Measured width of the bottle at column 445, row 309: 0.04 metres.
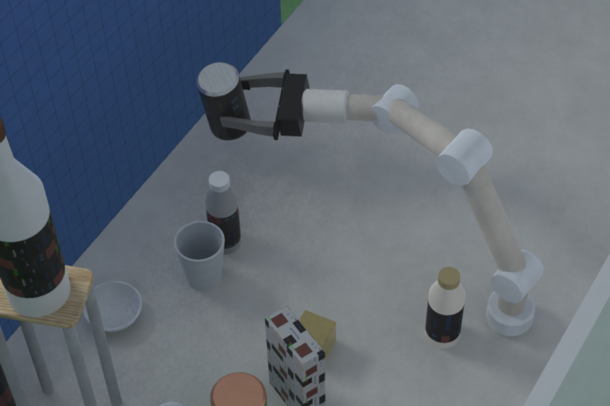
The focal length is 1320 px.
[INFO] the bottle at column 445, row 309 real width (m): 0.04
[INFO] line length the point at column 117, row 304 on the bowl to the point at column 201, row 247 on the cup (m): 0.12
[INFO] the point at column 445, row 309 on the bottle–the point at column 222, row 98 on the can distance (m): 0.38
